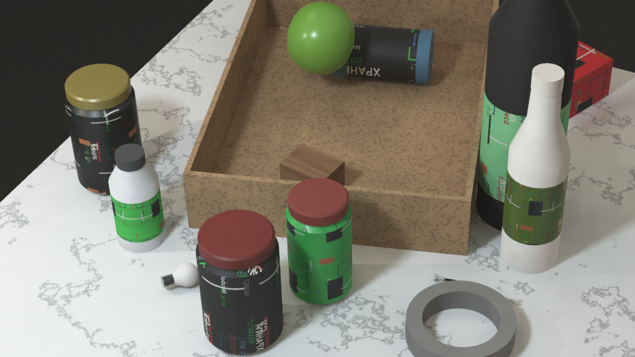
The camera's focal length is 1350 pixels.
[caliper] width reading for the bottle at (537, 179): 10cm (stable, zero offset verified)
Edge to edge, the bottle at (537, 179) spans 10cm.
